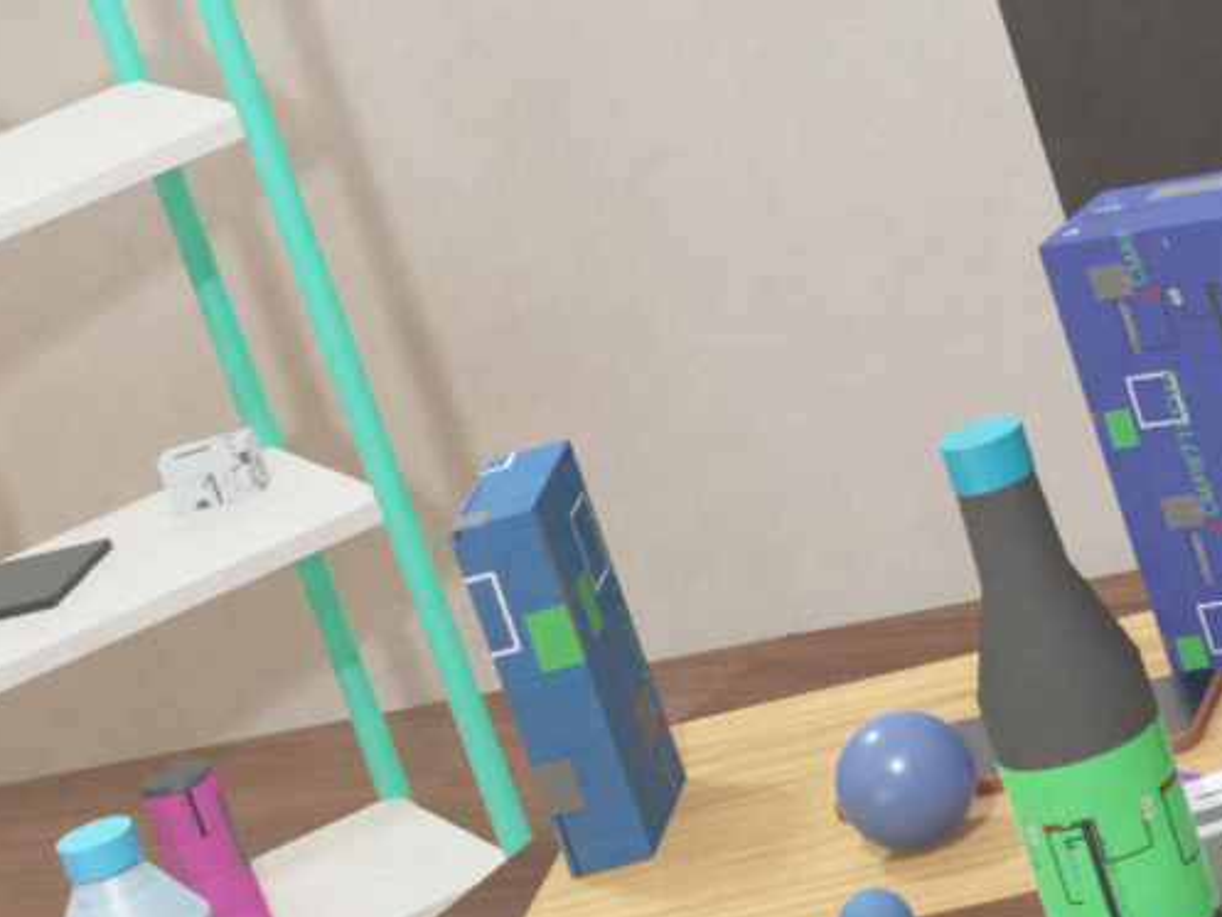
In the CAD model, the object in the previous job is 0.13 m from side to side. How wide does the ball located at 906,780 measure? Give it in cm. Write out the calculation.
Distance ≈ 239.8 cm
Edge pixels: (855, 730), (954, 829)
Size in the image = sqrt((954 - 855)^2 + (829 - 730)^2) = 140 px
Focal length ≈ 6070 px
Real size = distance * size in the image / focal length = 239.8 * 140 / 6070 = 5.5 cm
